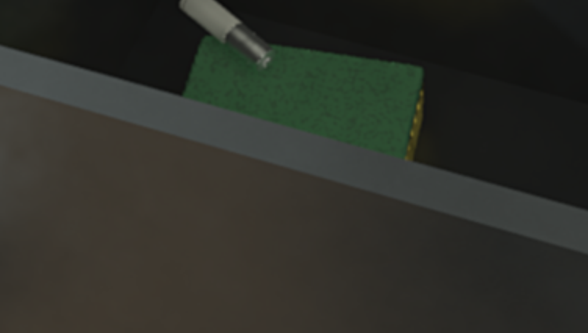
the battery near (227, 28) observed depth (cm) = 62.2
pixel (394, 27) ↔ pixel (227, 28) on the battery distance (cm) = 7.3
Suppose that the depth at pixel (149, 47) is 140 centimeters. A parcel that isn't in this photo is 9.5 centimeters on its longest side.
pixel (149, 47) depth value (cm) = 140
